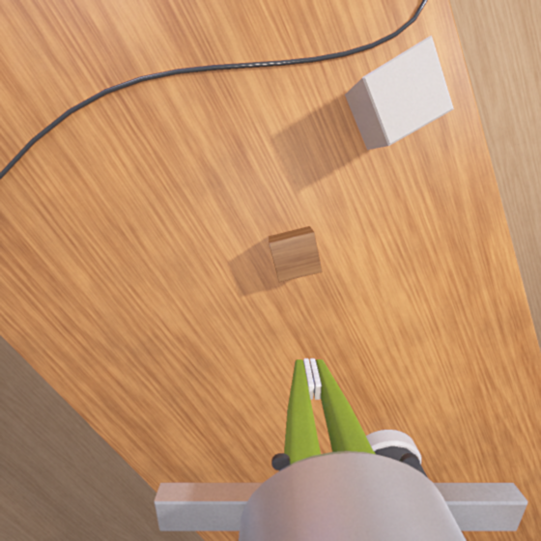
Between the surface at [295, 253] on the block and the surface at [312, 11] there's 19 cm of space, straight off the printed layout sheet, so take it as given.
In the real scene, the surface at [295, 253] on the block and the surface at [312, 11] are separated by 19 cm, point to point.
